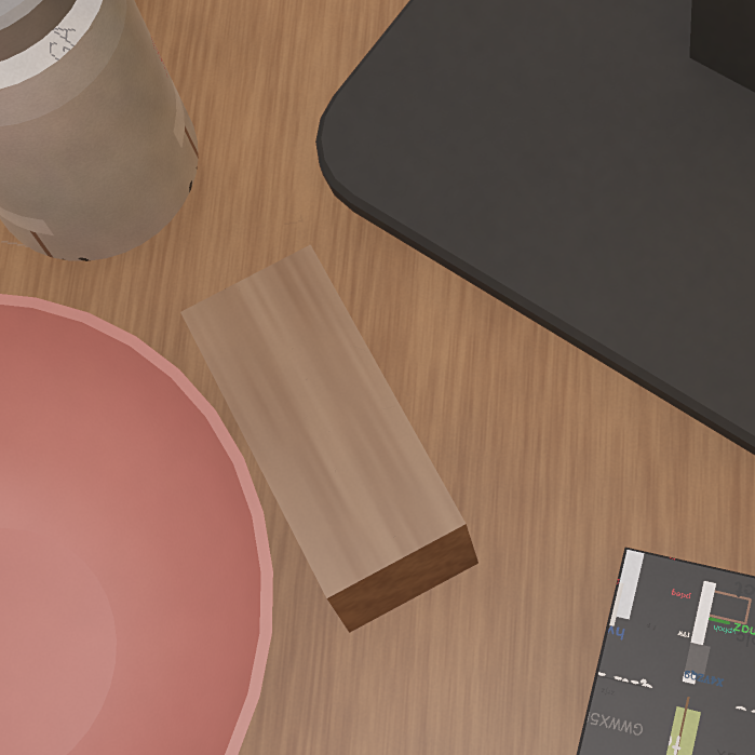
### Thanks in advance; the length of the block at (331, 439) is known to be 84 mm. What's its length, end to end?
84 mm

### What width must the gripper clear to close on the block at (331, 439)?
34 mm

